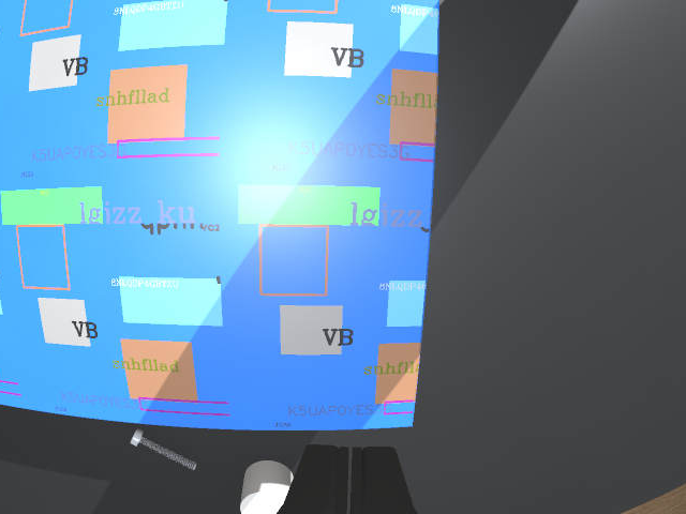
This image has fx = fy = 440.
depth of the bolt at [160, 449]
248 mm
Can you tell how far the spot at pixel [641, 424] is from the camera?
294 mm
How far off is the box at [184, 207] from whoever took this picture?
139 mm
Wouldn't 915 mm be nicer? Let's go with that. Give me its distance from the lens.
139 mm
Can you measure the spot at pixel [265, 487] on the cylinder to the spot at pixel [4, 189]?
211 mm
